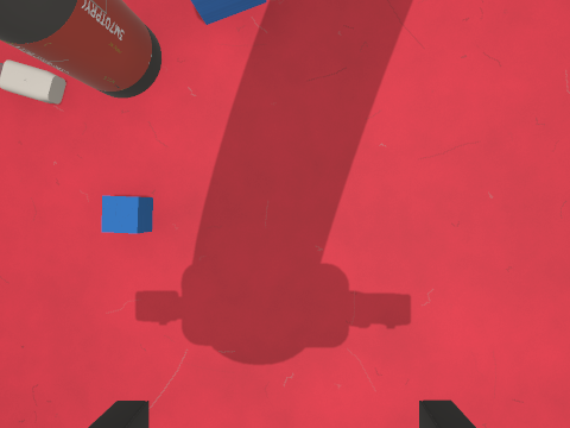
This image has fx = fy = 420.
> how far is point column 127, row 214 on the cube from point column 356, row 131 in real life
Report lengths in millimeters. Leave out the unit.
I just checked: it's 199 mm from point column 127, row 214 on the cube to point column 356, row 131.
199
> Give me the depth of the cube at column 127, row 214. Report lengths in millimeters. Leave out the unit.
338
